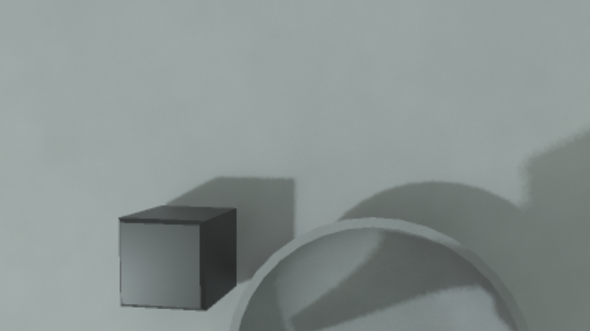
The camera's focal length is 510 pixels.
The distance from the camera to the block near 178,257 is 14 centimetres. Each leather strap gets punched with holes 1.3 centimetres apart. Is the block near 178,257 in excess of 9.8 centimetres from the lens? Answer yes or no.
Yes
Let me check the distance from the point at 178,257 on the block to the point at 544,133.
10.7 centimetres
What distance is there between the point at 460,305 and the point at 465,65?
6.9 centimetres
